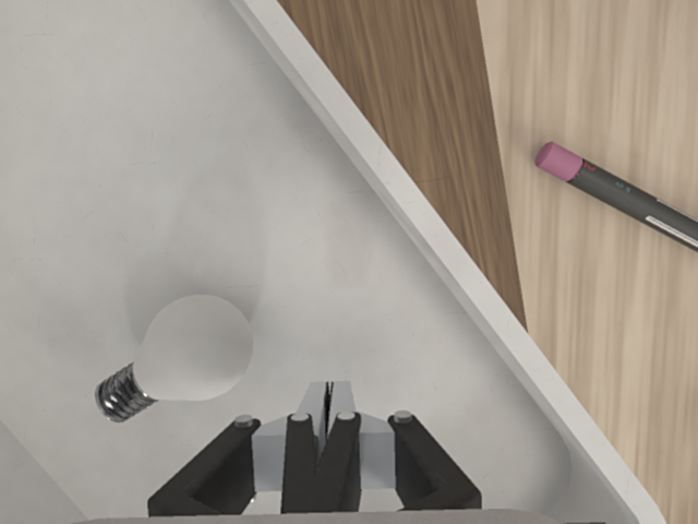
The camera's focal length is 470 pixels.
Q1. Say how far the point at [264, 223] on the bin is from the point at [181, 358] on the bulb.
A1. about 59 mm

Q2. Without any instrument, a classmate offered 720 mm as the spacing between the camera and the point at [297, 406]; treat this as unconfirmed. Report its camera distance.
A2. about 188 mm

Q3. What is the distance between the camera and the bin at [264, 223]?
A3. about 180 mm

